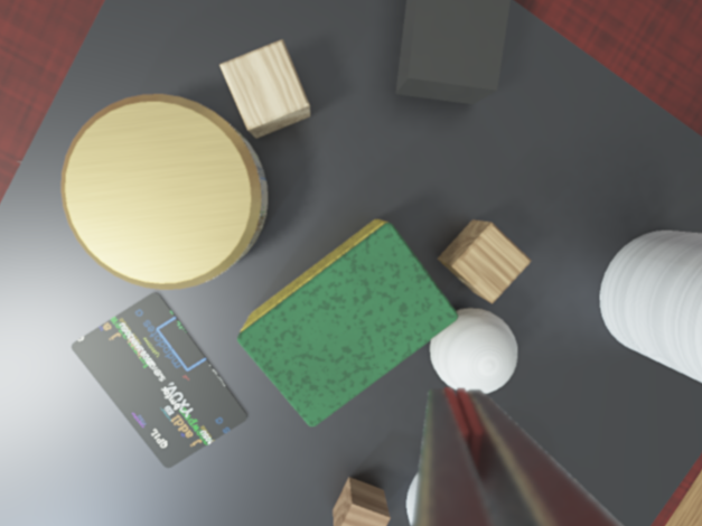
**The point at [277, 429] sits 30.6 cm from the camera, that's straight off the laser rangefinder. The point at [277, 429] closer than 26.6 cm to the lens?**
No

